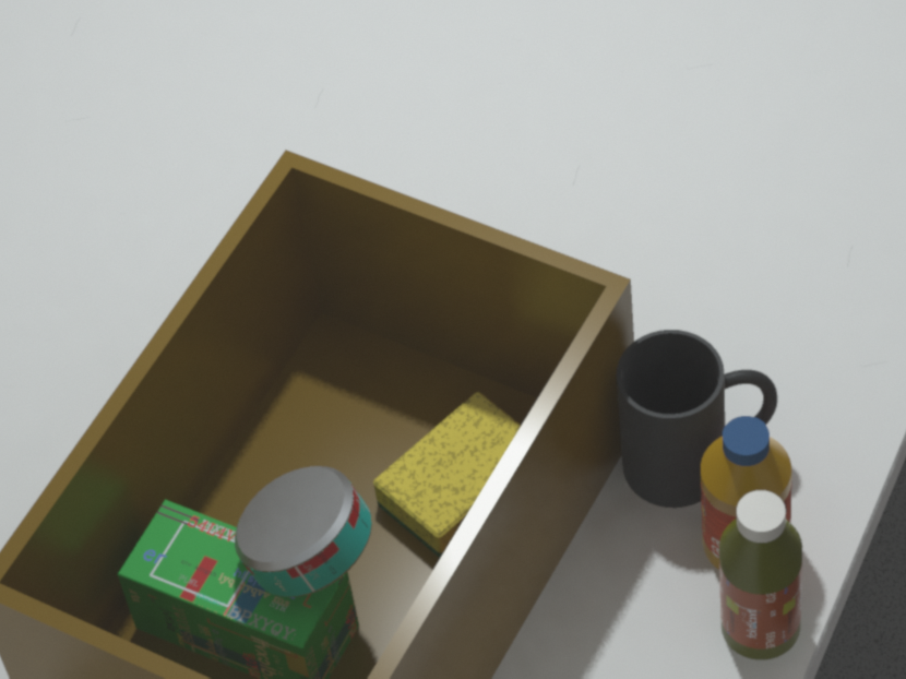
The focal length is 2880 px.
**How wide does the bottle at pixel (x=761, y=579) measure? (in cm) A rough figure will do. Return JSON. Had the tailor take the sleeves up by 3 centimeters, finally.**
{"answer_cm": 5}

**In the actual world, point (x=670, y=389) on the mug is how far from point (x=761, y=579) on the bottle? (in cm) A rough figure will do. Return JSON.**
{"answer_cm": 20}

